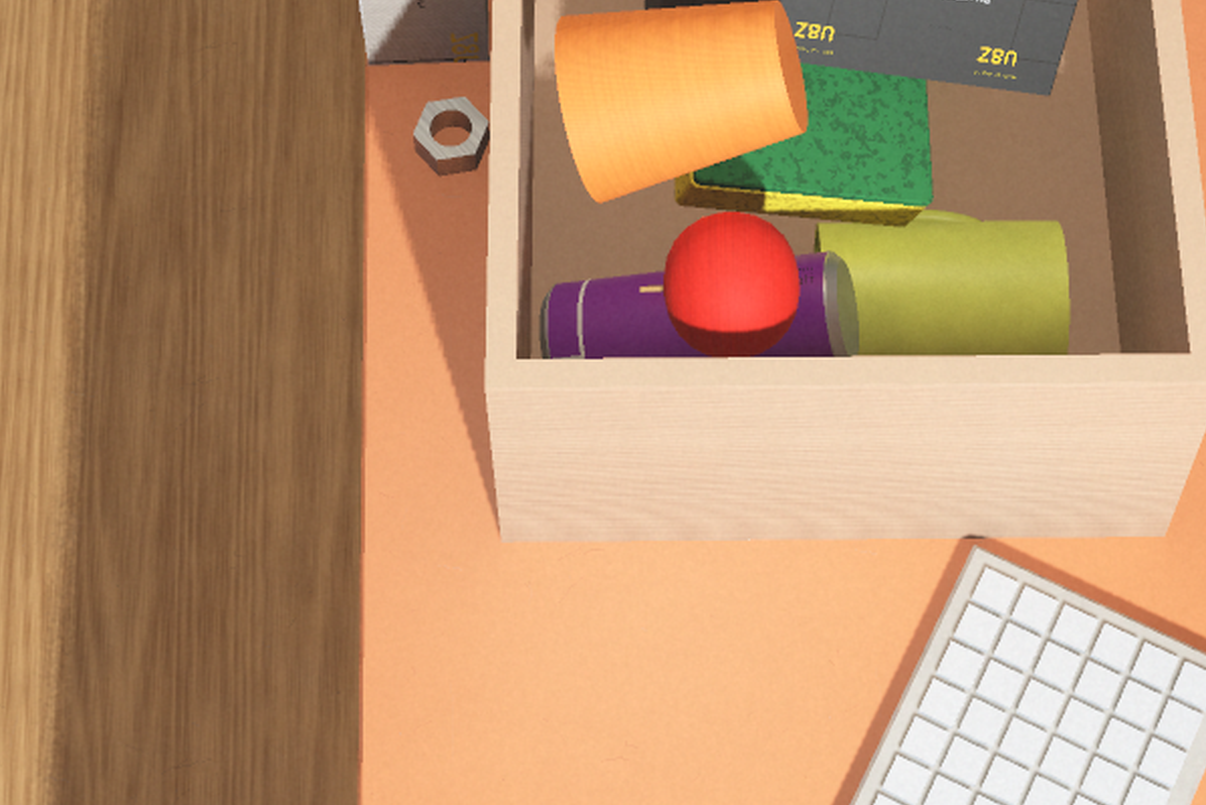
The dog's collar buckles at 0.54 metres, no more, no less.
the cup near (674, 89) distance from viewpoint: 1.3 metres
